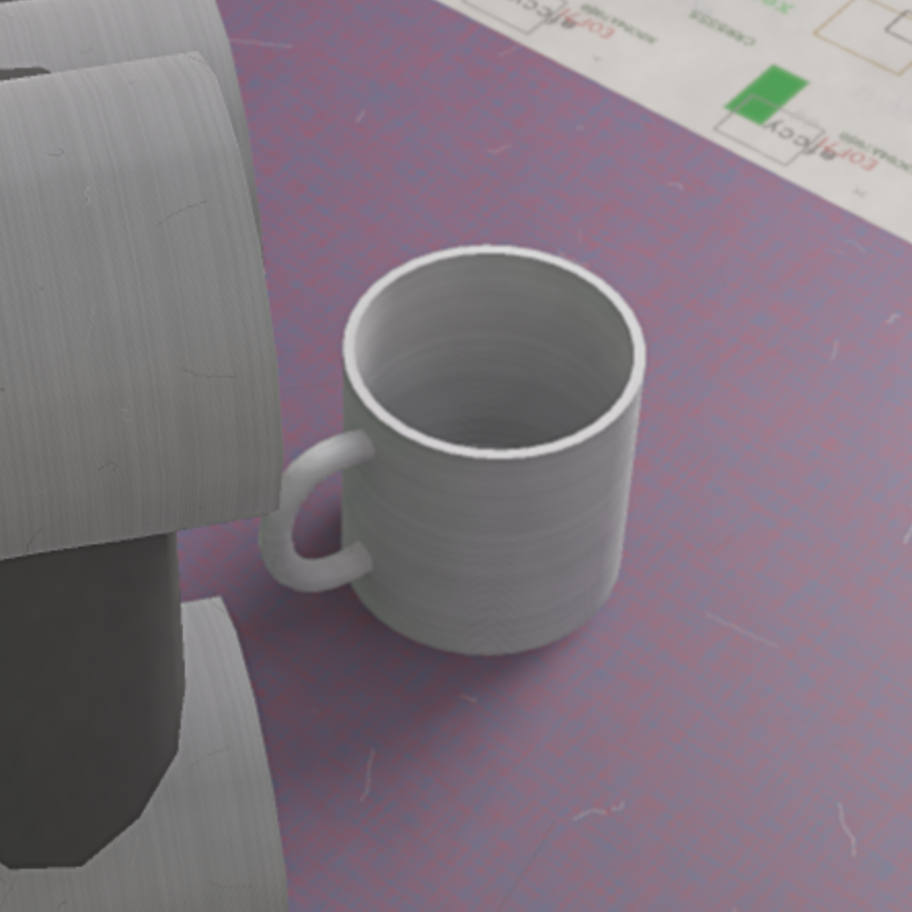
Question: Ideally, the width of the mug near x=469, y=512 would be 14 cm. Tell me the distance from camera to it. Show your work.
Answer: Real span ~ 9.6 cm
Edge pixels: (343, 388), (624, 507)
Apparent span = sqrt((624 - 343)**2 + (507 - 388)**2) = 305 px
Focal length ~ 2830 px
Distance from the camera = focal length * real span / apparent span = 2830 * 9.6 / 305 = 89.1 cm
